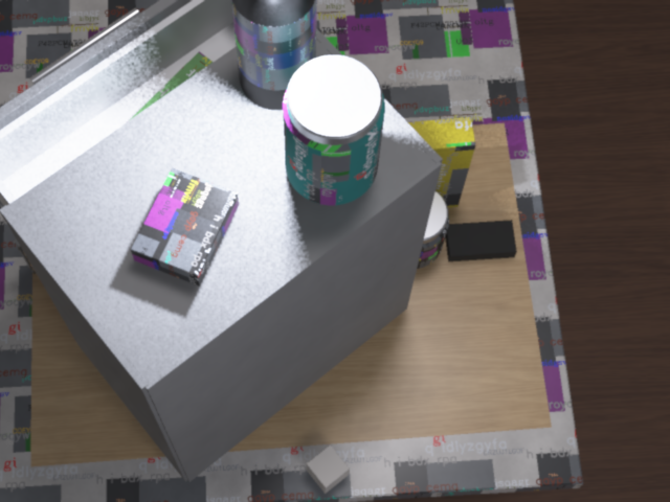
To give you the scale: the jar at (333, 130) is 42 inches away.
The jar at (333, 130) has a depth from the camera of 42 inches.
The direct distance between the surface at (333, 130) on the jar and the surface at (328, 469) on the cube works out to 23 inches.
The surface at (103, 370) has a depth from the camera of 58 inches.
